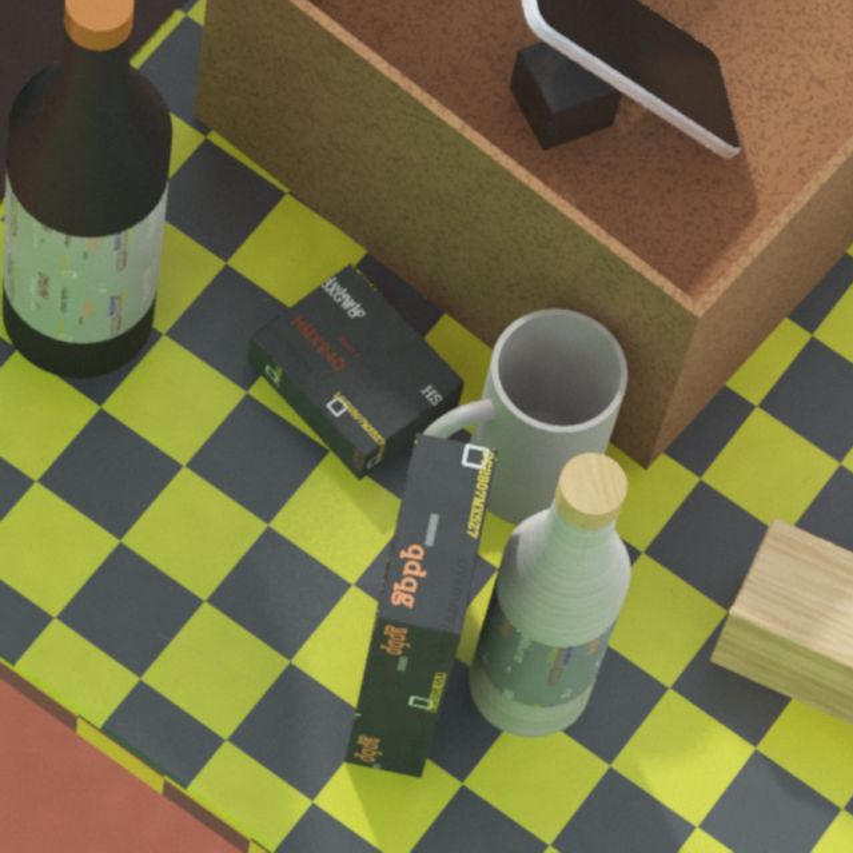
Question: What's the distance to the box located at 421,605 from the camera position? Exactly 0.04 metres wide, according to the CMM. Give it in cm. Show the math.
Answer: True size ≈ 4.0 cm, as given
Opposite edges: (380, 597), (465, 615)
Apparent size = √((465 − 380)² + (615 − 597)²) = 87 px
Focal length ≈ 4410 px
Distance from the camera = focal length × true size / apparent size = 4410 × 4.0 / 87 = 202.8 cm
